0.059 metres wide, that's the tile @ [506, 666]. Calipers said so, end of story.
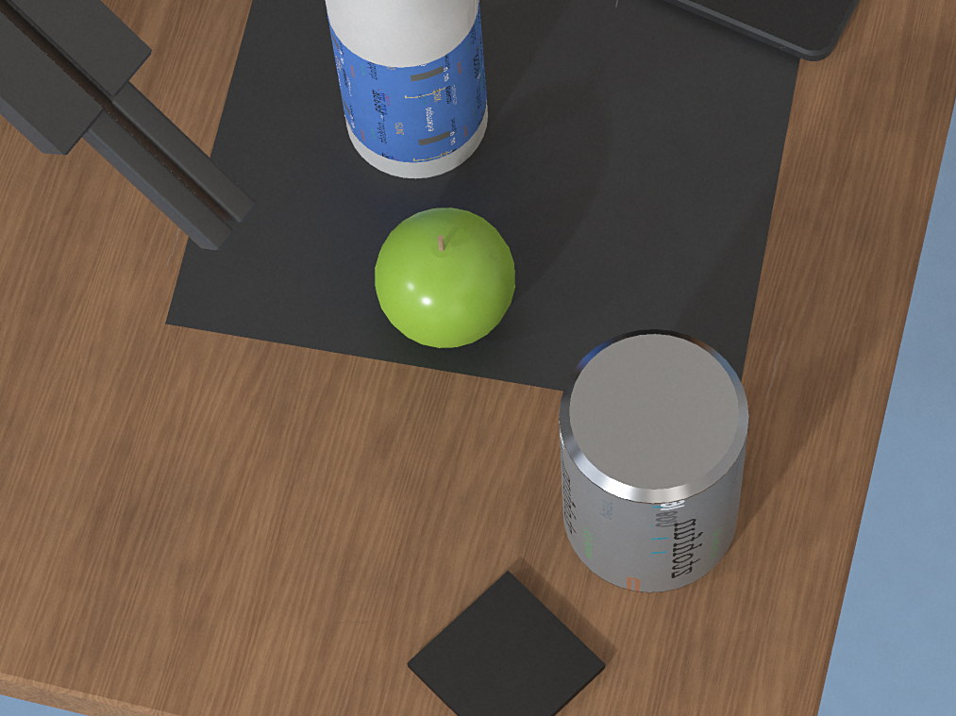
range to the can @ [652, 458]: 1.122 metres
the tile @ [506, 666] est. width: 0.059 metres
